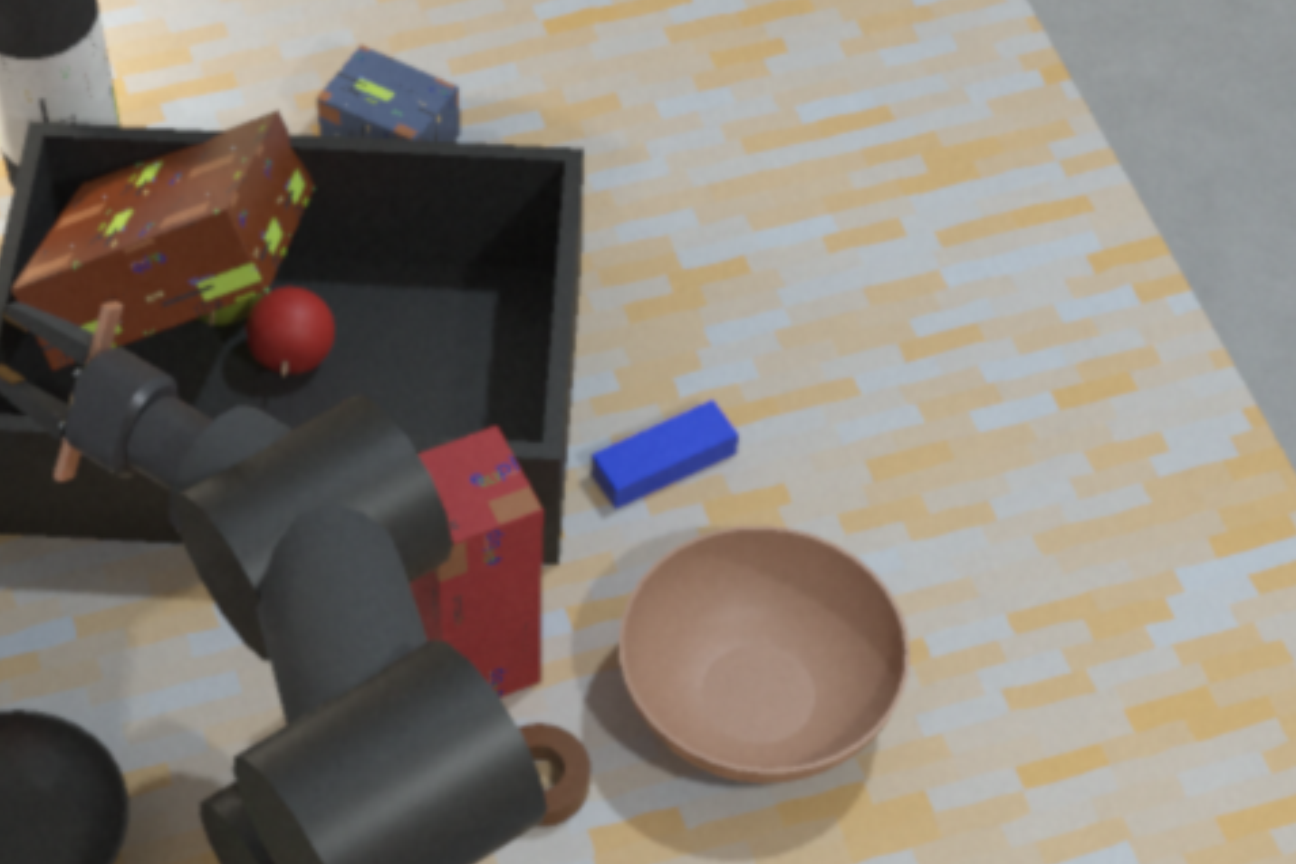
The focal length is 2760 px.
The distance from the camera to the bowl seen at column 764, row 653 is 1.78 m.
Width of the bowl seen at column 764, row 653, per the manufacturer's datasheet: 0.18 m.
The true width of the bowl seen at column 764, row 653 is 0.18 m.
